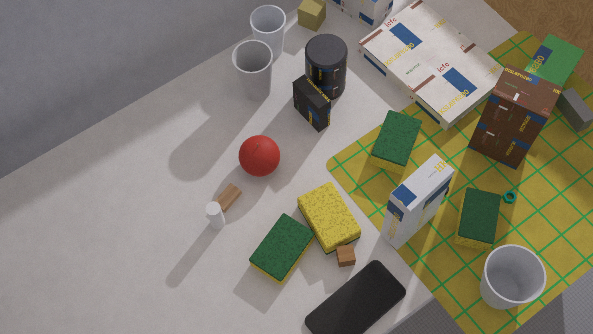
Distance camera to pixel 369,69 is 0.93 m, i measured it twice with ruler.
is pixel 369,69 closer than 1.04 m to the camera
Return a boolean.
true
